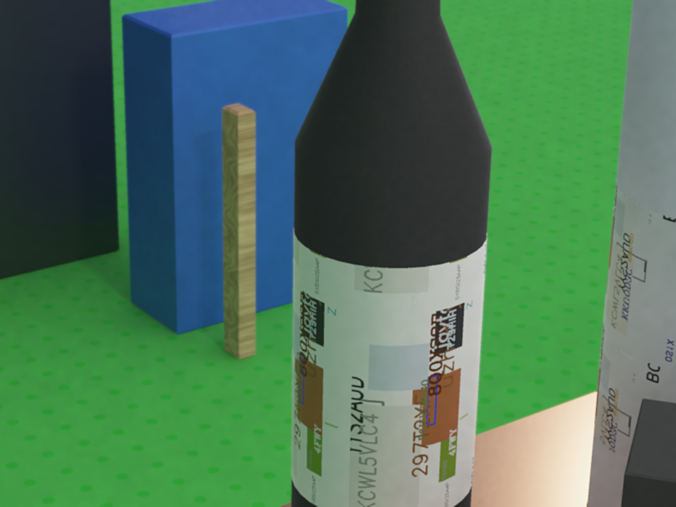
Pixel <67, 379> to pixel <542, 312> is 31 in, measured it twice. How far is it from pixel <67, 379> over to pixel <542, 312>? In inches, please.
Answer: 31 in.
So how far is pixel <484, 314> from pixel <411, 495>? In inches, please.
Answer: 80.4 in.
